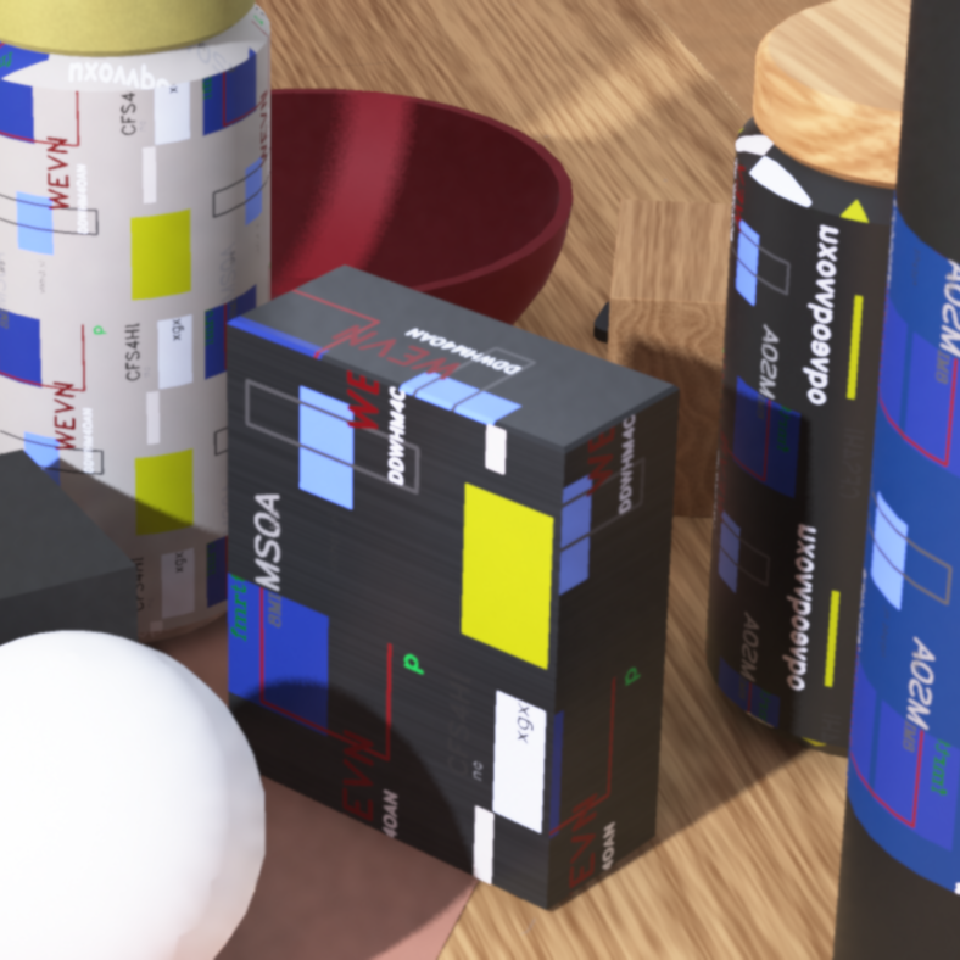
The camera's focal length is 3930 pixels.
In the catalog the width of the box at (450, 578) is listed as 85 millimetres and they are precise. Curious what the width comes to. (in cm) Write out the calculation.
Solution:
Real span = 8.5 cm (from the question)
No estimate is needed, so the answer is 8.5 cm.
